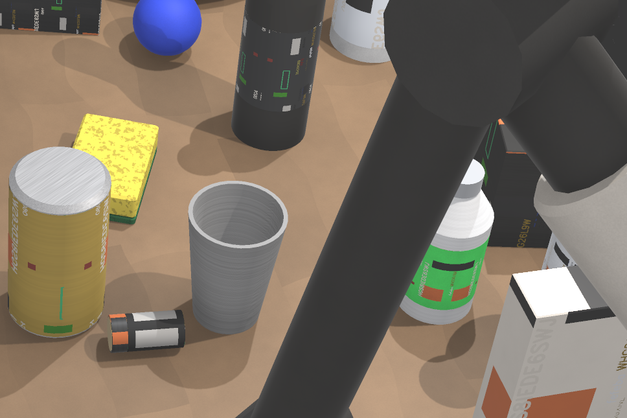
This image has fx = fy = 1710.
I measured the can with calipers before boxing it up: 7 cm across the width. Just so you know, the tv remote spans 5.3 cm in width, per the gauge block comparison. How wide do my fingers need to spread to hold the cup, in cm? 6.3 cm wide.
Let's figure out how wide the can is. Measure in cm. 7 cm wide.
